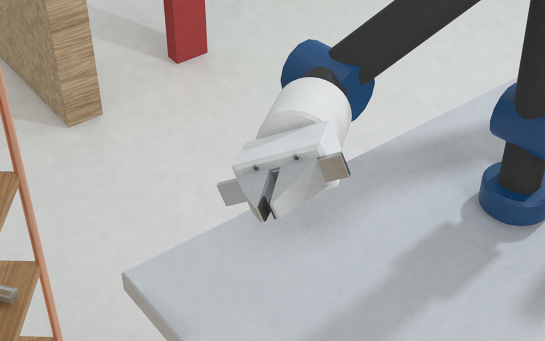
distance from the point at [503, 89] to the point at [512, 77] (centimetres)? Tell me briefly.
About 164.2 cm.

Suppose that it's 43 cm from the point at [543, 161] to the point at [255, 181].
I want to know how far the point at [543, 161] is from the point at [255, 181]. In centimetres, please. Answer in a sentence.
I'll go with the given 43 cm.

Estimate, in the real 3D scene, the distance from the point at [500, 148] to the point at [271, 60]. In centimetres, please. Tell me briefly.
193.6 cm

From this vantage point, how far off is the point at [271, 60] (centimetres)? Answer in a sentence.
It's 301.9 cm away.

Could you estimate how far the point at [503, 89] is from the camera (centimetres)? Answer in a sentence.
The camera is 124.8 cm from the point at [503, 89].

